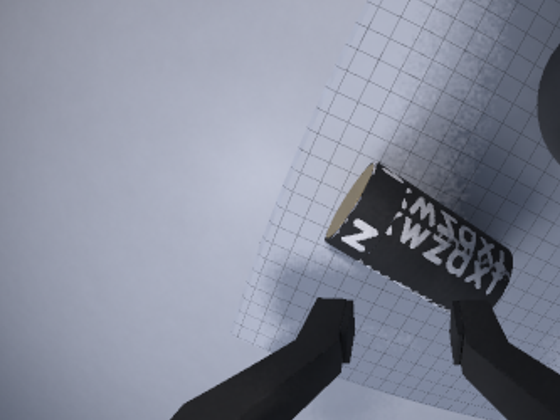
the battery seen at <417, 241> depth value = 124 millimeters
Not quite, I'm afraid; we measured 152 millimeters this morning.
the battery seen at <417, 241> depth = 152 millimeters
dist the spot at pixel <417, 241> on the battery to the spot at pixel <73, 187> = 1270 millimeters
